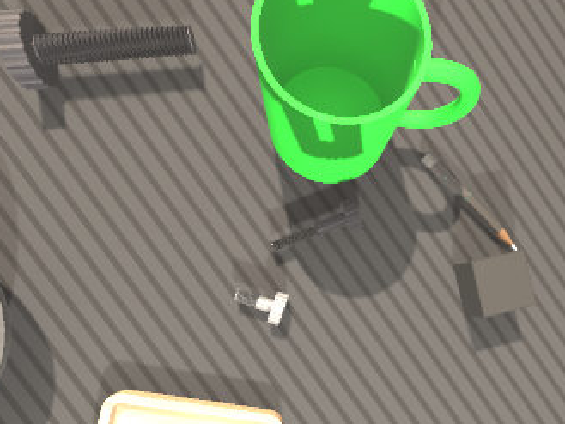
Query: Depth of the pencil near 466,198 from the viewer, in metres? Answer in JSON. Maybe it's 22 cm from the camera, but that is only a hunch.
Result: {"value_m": 0.278}
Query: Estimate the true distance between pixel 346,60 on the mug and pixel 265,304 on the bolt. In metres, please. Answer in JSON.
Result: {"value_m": 0.155}
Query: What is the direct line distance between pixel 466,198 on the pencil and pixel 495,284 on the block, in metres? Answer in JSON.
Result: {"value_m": 0.061}
